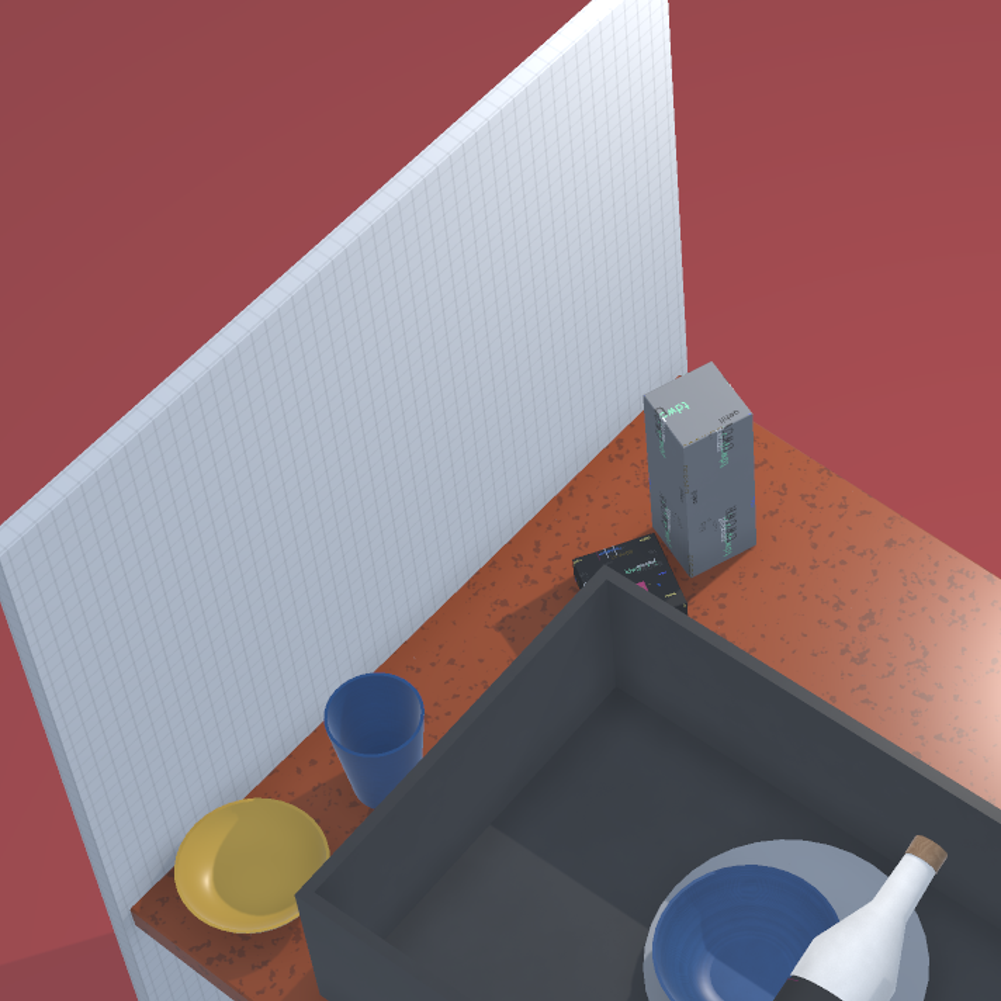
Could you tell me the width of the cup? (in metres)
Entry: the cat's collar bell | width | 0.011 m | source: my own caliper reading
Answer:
0.09 m
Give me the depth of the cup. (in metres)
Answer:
3.07 m
